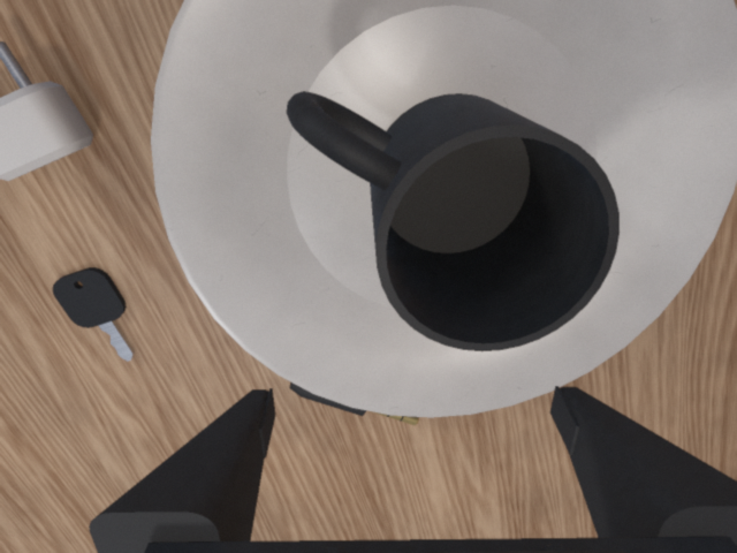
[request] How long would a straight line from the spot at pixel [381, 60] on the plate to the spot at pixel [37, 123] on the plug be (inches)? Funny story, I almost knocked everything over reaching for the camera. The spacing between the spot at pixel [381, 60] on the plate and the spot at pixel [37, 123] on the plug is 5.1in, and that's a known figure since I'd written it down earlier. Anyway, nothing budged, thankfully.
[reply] 5.1in
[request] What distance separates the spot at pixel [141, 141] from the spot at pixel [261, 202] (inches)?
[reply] 2.2in
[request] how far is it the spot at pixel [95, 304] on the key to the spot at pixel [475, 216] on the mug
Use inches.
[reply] 7.2in
